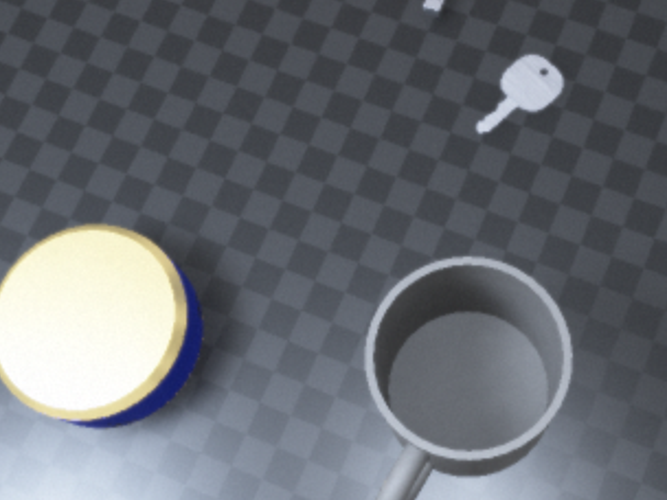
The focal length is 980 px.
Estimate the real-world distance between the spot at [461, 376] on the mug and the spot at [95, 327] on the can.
About 156mm.
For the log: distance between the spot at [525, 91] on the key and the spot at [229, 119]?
About 141mm.
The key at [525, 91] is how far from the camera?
About 460mm.
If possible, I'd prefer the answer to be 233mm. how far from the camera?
The camera is 460mm from the key at [525, 91].
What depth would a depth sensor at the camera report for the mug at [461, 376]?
Maybe 422mm.
